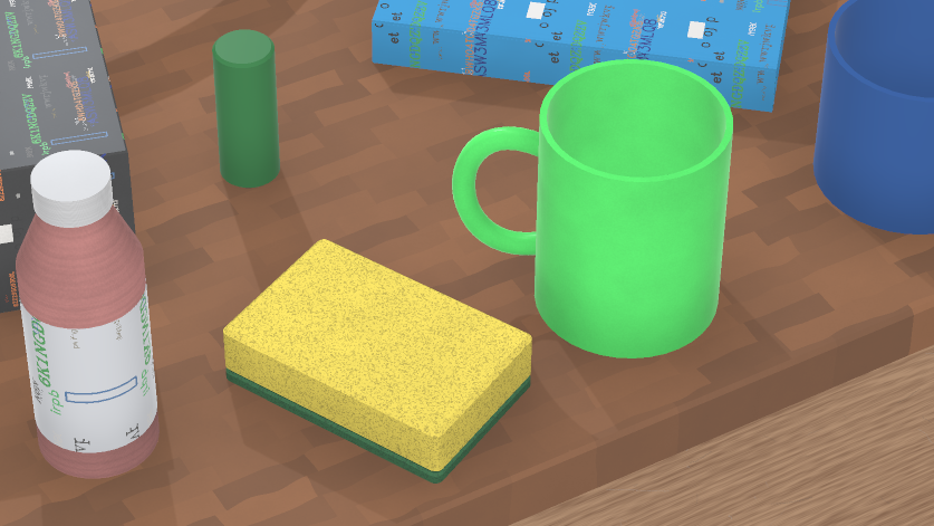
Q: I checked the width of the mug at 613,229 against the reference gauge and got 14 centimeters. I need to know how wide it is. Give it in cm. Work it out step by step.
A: Real span = 14.0 cm, as given
So the width is 14.0 cm.
